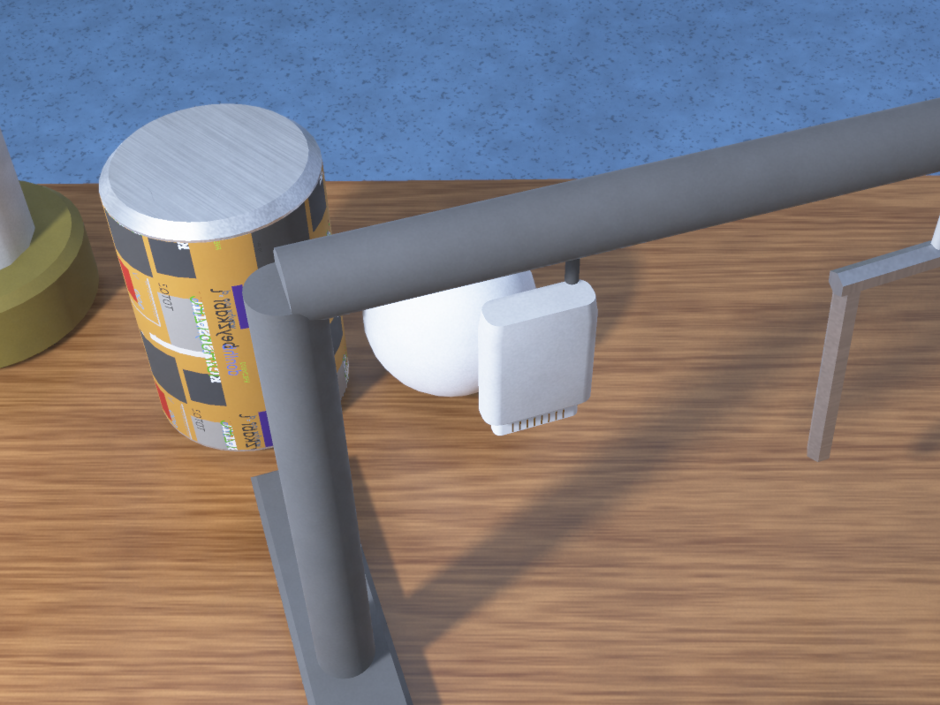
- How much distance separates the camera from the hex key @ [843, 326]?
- About 13.3 inches.
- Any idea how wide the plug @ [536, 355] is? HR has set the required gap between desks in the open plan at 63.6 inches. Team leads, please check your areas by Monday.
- About 1.2 inches.
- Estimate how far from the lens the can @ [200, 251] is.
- About 14.8 inches.
